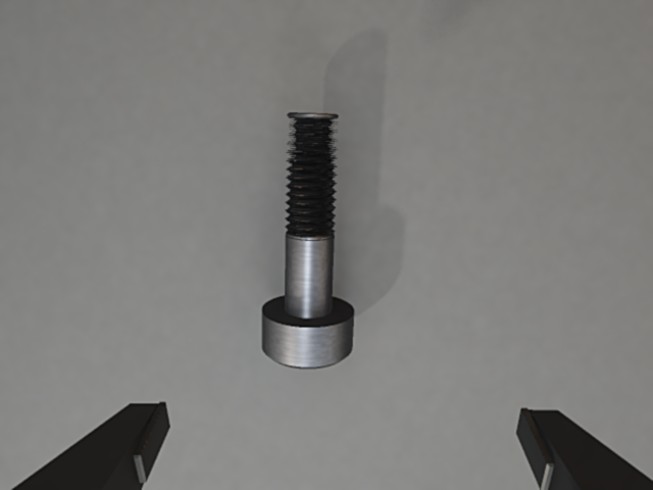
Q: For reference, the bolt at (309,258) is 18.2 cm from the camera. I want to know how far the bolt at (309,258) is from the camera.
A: 18.2 cm.
